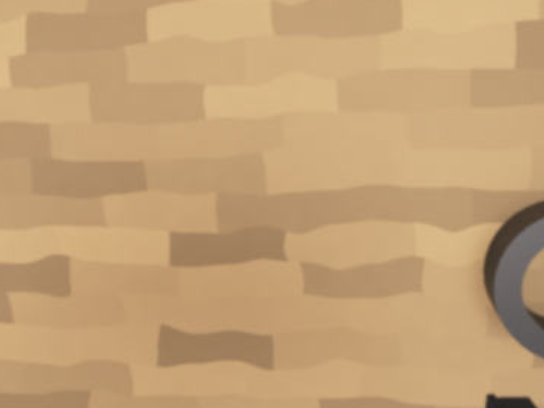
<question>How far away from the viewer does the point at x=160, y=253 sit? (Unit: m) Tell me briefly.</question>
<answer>It's 0.263 m away.</answer>
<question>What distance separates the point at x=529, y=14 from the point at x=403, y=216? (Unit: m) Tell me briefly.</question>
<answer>Around 0.073 m.</answer>
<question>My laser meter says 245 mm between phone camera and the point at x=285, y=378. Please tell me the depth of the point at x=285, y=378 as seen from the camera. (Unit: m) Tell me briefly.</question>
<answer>You said it's 0.245 m.</answer>
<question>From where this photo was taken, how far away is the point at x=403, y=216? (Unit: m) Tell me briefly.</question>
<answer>0.231 m from the camera.</answer>
